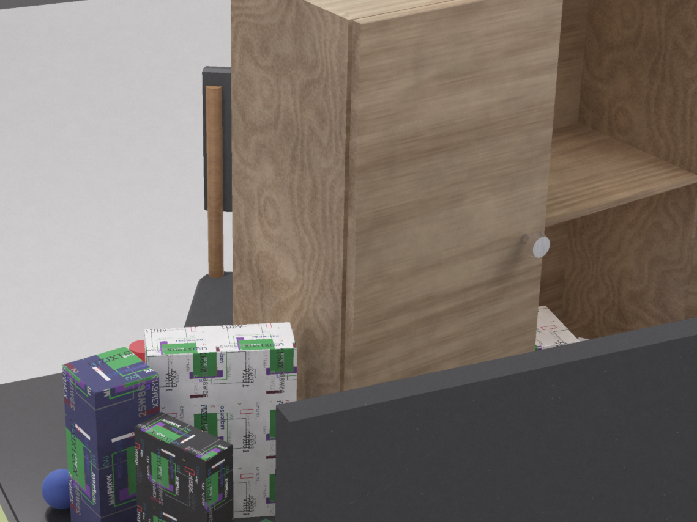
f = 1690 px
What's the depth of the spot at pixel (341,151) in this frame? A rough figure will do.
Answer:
About 1.6 m from the camera.
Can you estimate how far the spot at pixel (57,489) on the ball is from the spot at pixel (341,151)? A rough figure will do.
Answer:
It comes to 0.5 m.
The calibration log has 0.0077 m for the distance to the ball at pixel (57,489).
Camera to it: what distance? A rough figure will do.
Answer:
It looks closer to 1.8 m, so I'd double-check that 0.0077 m.
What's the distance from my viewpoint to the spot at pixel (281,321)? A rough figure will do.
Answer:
I'd say 1.8 m.
